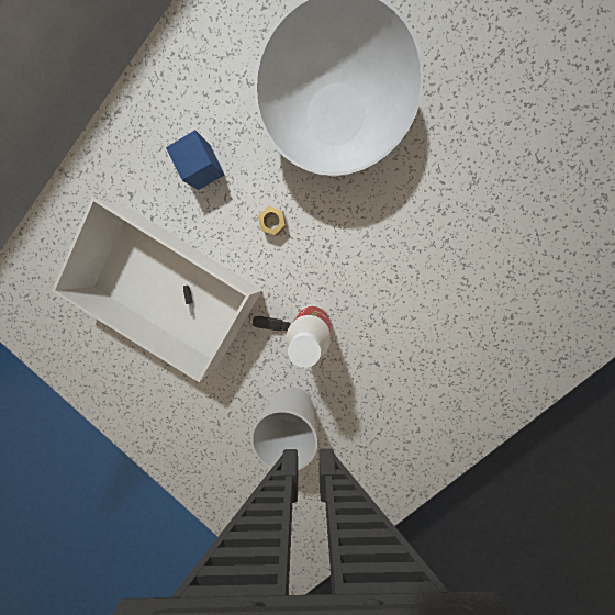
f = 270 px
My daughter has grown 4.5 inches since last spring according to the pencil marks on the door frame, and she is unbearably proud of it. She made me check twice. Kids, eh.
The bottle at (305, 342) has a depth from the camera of 9.7 inches.
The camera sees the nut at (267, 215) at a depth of 14.2 inches.
